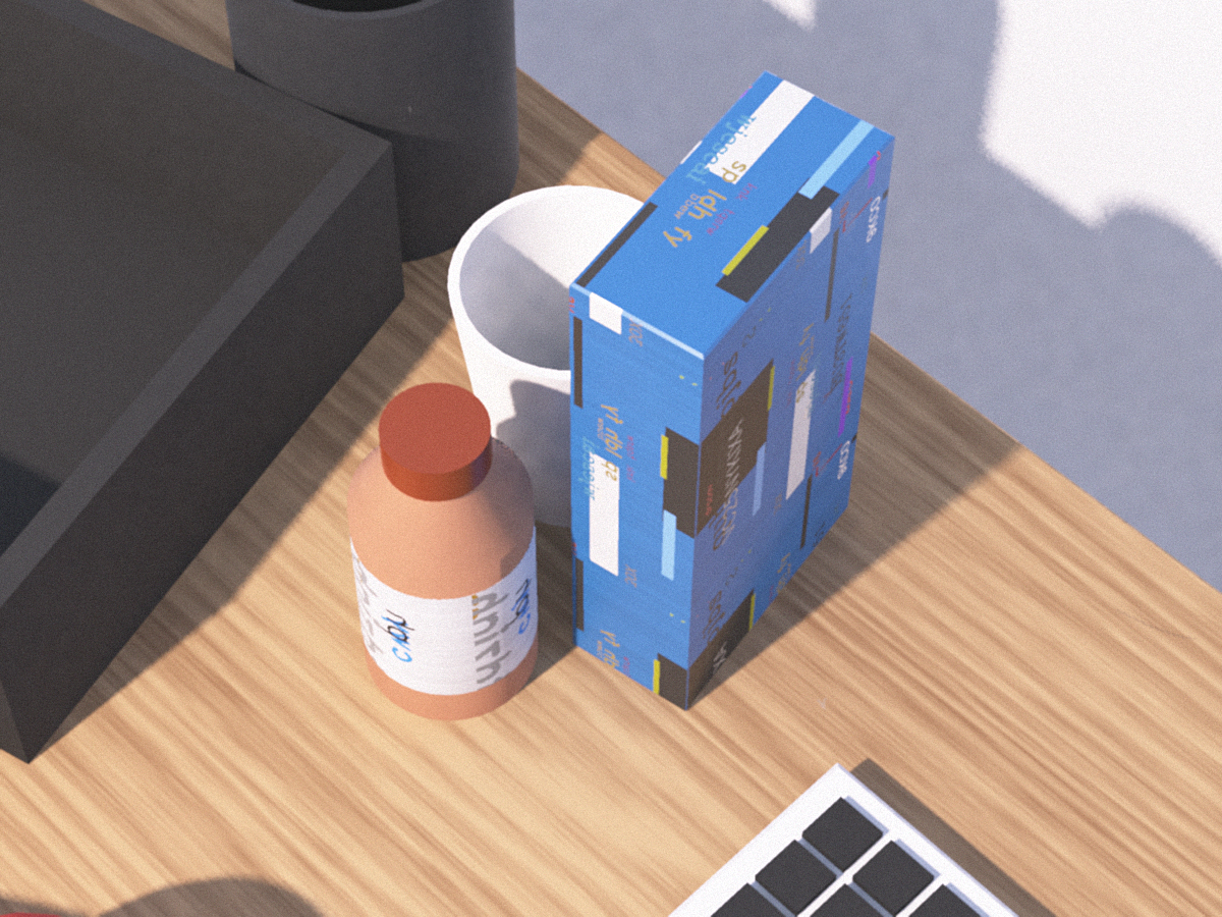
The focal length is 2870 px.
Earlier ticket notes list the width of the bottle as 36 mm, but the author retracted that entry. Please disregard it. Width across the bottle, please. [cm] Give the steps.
Depth ~ 79.0 cm
Endpoints: (352, 556), (534, 547)
Size in the image = sqrt((534 - 352)**2 + (556 - 547)**2) = 182 px
Actual size = depth * size in the image / focal length = 79.0 * 182 / 2870 = 5.0 cm
